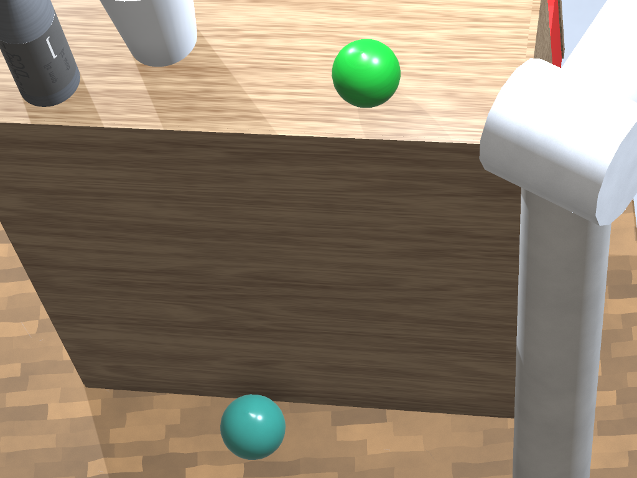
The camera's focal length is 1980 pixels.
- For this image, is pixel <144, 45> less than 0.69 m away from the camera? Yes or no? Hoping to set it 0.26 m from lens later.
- No.
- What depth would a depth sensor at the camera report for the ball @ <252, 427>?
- It's about 1.98 m away.
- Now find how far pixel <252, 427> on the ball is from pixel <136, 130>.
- ~0.43 m
